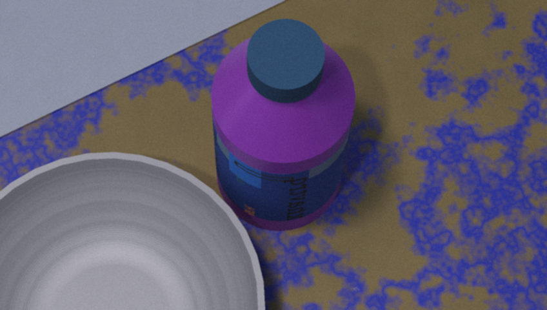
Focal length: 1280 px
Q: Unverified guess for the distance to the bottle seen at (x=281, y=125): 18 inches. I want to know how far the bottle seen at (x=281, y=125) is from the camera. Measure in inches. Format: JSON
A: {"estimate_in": 19.9}
